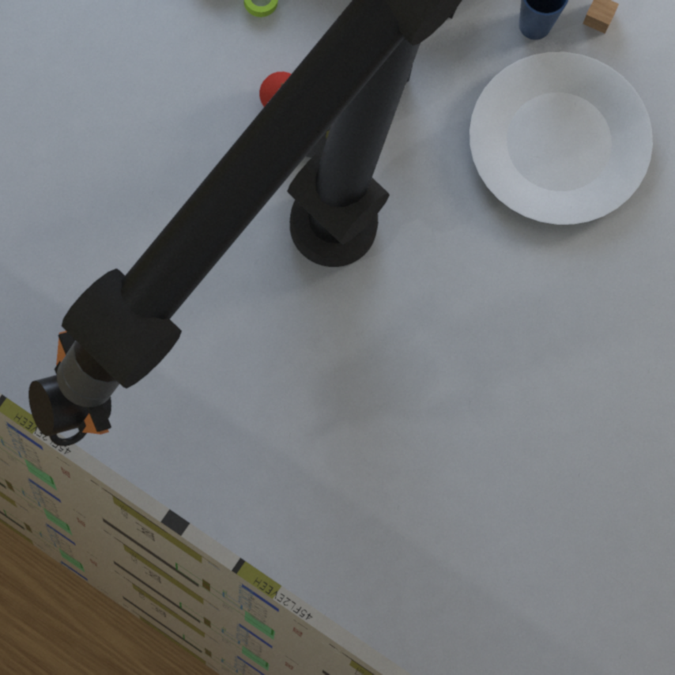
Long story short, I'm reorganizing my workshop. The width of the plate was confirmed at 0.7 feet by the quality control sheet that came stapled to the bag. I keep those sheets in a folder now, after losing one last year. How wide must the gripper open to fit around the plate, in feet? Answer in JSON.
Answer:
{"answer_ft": 0.7}
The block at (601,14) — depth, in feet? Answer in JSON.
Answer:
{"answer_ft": 9.3}
